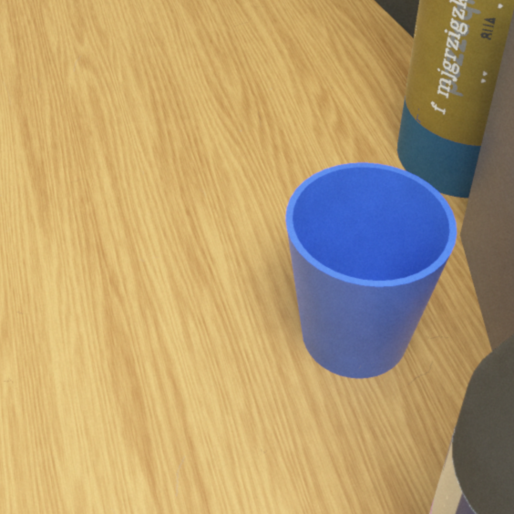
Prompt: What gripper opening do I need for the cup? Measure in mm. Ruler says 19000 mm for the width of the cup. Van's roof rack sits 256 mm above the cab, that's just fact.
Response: I think there's been a mix-up: it looks like 67 mm, not 19000 mm.

